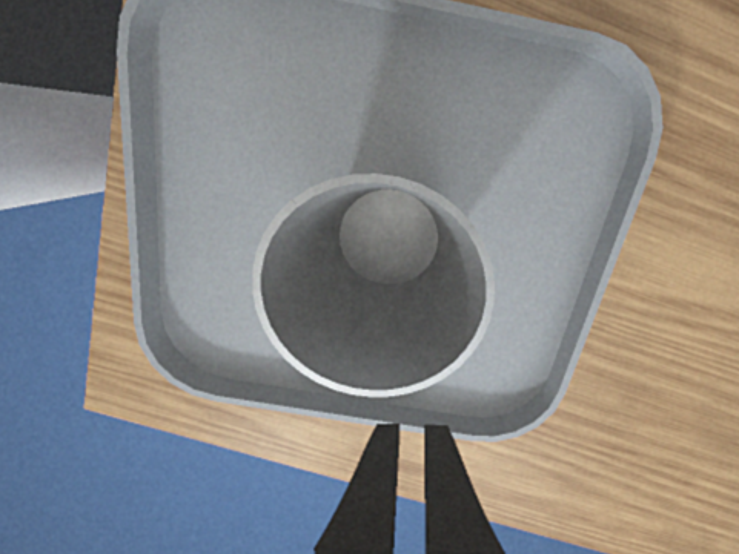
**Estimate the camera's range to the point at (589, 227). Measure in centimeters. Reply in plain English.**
It's roughly 19.8 centimeters from the lens.

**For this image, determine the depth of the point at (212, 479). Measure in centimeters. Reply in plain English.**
Somewhere near 153.8 centimeters.

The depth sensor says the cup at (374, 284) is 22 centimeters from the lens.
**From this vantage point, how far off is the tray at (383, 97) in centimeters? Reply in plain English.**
18.9 centimeters from the camera.

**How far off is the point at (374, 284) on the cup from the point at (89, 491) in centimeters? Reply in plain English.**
Straight line: 194.9 centimeters.

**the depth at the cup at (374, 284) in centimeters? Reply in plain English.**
It's 22 centimeters away.

